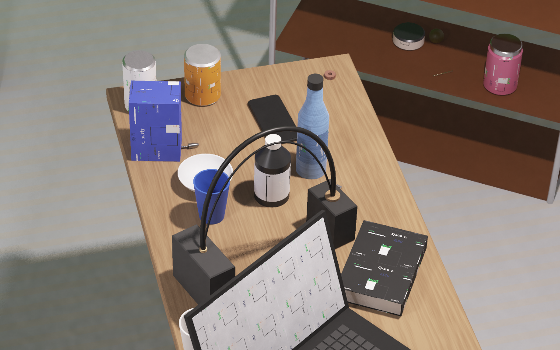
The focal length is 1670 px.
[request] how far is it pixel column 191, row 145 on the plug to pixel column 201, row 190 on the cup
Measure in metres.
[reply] Just about 0.18 meters.
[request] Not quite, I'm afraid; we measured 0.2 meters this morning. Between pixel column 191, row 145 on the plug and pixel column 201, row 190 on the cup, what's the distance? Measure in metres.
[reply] Straight line: 0.2 meters.
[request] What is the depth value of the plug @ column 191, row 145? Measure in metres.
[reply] 3.76 meters from the camera.
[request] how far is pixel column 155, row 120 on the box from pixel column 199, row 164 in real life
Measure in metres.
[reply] I get 0.14 meters.
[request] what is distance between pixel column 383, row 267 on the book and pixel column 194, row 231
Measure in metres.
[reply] 0.4 meters
